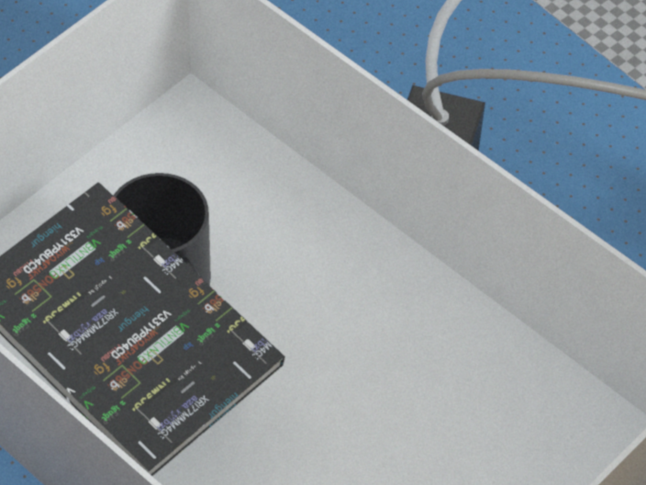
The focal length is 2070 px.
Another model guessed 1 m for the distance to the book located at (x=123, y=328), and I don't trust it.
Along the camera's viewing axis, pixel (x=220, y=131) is 1.9 m out.
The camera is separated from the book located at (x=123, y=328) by 1.6 m.
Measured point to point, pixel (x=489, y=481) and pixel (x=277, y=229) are 0.3 m apart.
